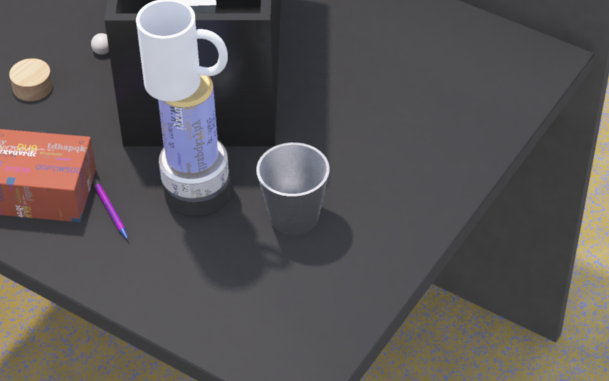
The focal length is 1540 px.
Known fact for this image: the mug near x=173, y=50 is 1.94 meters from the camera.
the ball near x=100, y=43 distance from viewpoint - 2.36 meters
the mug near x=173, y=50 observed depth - 1.94 meters
